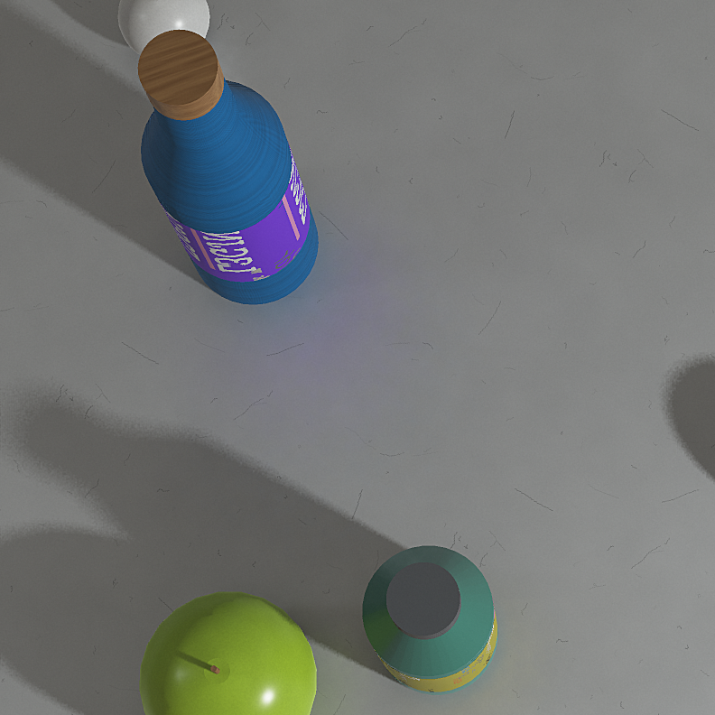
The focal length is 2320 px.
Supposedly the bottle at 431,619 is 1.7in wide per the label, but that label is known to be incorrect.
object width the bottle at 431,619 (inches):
2.1
